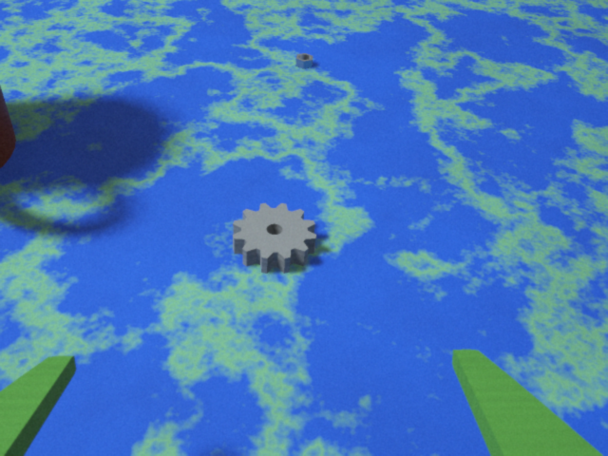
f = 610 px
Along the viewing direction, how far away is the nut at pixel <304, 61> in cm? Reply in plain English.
Close to 35.7 cm.
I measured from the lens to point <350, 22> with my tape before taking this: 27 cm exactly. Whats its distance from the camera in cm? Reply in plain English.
27 cm, going by the figure you gave.
